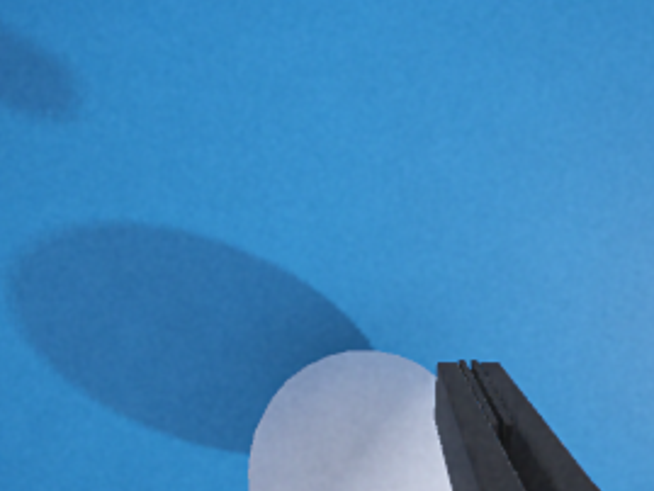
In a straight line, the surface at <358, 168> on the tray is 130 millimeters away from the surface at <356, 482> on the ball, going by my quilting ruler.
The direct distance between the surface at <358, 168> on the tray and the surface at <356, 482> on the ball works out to 130 millimeters.
